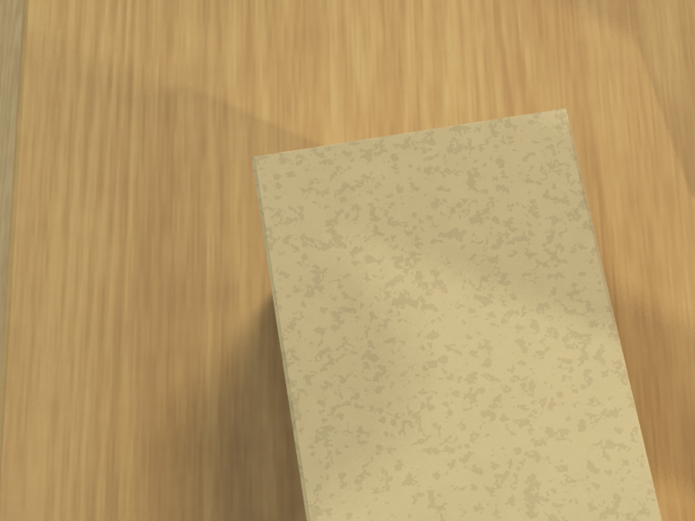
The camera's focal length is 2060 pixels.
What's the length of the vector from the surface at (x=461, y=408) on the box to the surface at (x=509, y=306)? Estimated: 1 inch.
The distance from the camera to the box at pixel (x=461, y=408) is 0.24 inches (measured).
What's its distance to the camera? It looks closer to 17.1 inches, so I'd double-check that 0.24 inches.
